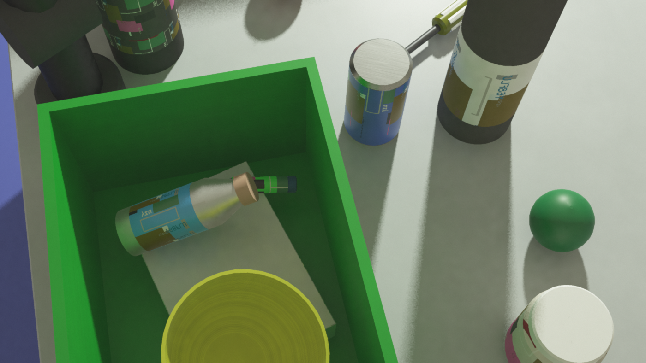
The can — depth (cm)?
78.2 centimetres

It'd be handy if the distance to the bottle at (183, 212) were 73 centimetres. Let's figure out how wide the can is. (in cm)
6.4 centimetres

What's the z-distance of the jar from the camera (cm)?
69.3 centimetres

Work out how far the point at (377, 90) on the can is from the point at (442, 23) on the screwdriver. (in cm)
20.7 centimetres

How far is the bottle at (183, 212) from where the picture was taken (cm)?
72 centimetres

